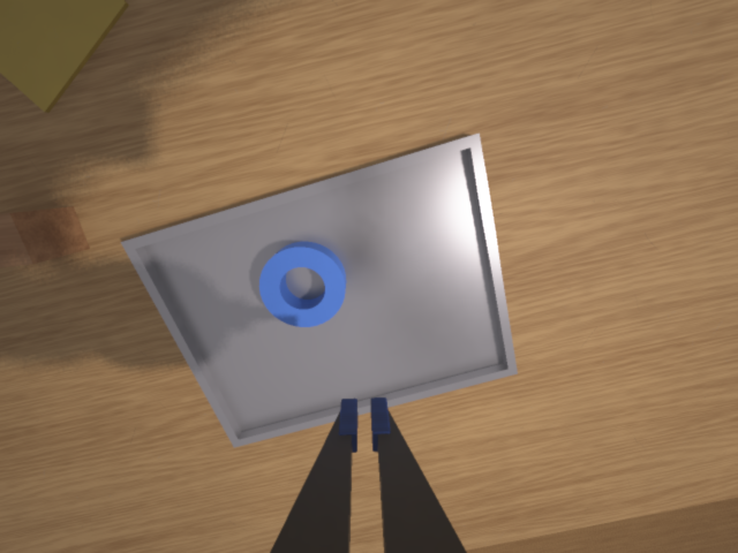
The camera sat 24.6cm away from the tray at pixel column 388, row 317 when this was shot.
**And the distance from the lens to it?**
Depth: 24.6cm.

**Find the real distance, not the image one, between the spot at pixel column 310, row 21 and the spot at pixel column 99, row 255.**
Straight line: 21.6cm.

